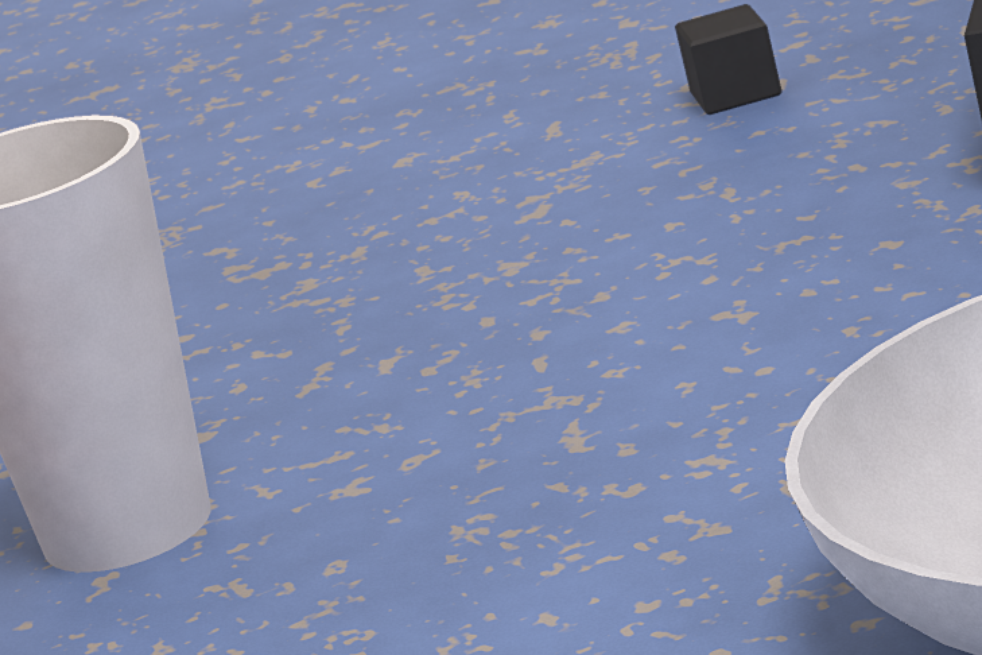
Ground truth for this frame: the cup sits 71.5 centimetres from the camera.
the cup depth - 71.5 centimetres
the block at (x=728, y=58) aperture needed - 2.4 centimetres
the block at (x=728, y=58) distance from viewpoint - 91.3 centimetres
